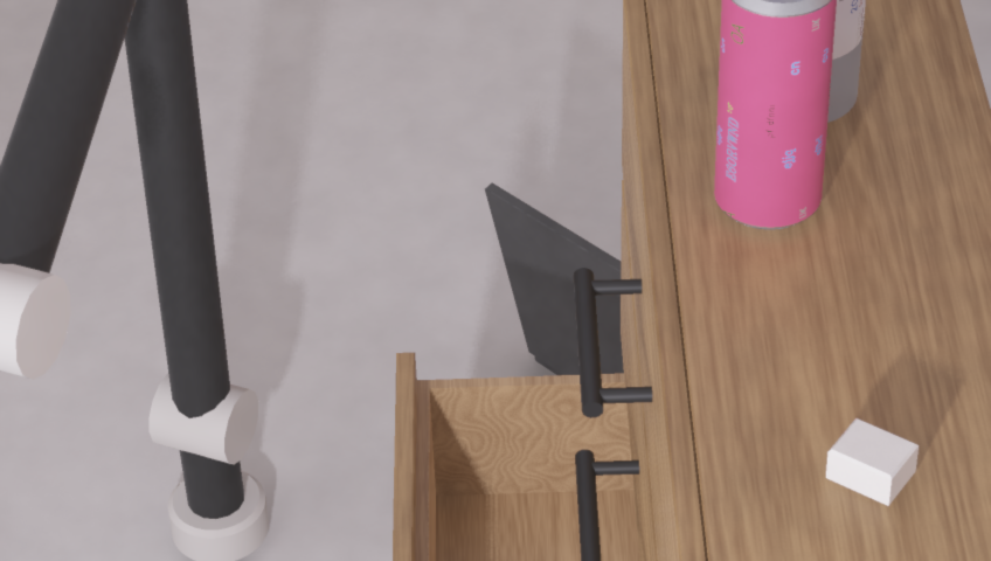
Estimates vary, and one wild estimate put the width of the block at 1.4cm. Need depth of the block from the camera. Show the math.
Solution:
True span ≈ 3.5 cm
Edges: (834, 444), (909, 478)
Apparent span = √((909 - 834)² + (478 - 444)²) = 82 px
Focal length ≈ 2470 px
Distance from the camera = focal length · true span / apparent span = 2470 · 3.5 / 82 = 105.4 cm
